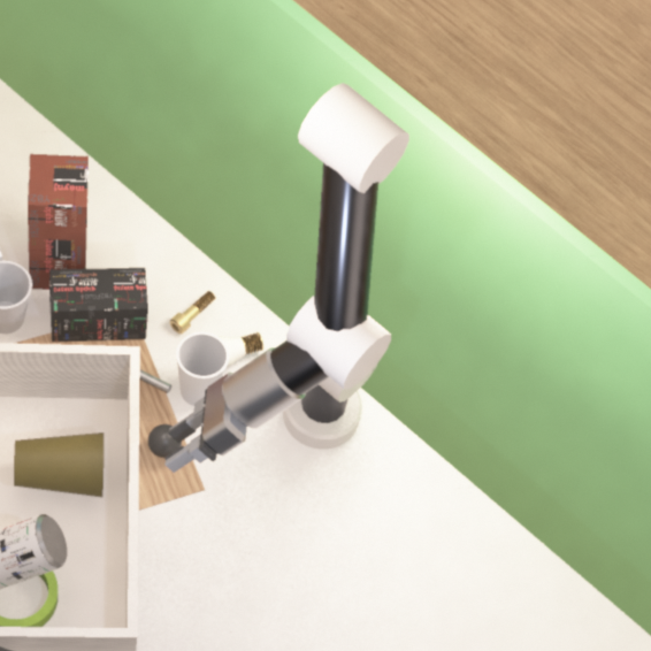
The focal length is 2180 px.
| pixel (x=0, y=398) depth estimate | 274 cm. |
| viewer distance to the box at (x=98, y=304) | 273 cm. |
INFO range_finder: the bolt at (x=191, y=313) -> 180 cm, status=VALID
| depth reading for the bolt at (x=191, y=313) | 180 cm. |
